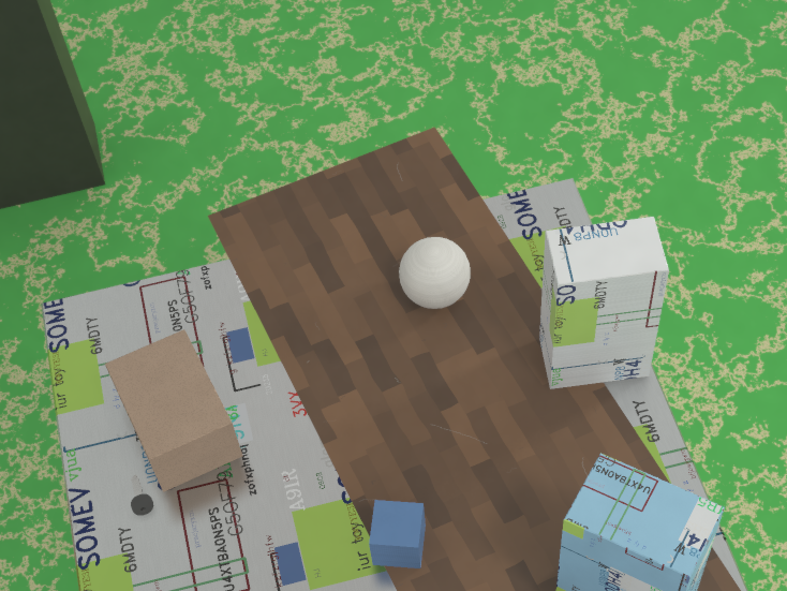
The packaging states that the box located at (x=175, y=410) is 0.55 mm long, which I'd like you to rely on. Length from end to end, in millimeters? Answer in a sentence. I think there's been a mix-up: it looks like 126 mm, not 0.55 mm.
